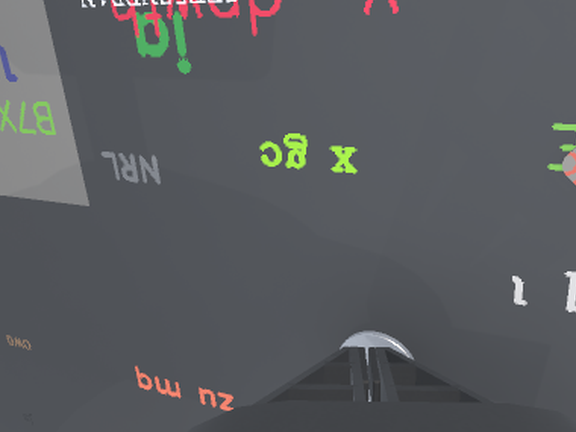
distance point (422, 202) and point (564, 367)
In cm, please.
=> 5.4 centimetres
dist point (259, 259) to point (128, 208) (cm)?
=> 4.6 centimetres
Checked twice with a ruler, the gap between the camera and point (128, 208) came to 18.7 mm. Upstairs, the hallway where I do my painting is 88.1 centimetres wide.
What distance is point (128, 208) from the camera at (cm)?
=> 18.7 mm can't be right. It looks like about 18.7 centimetres.
